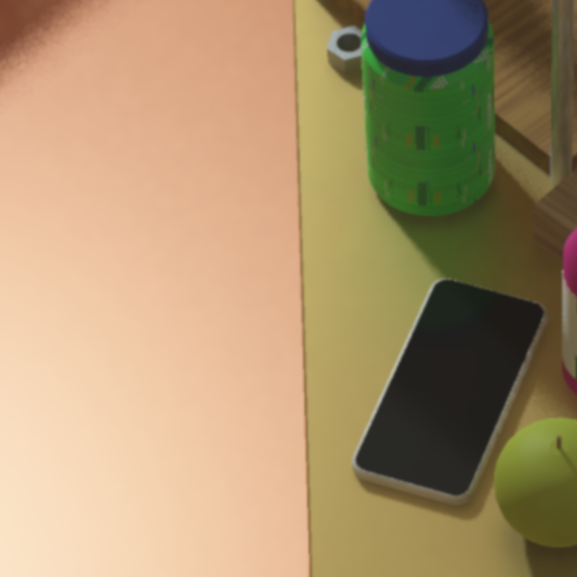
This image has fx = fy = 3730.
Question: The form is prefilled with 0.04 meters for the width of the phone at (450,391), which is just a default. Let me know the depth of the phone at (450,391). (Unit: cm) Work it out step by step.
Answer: Actual size ≈ 7.4 cm
Opposite edges: (394, 366), (507, 415)
Apparent size = √((507 - 394)² + (415 - 366)²) = 123 px
Depth = focal length · actual size / apparent size = 3730 · 7.4 / 123 = 224.4 cm
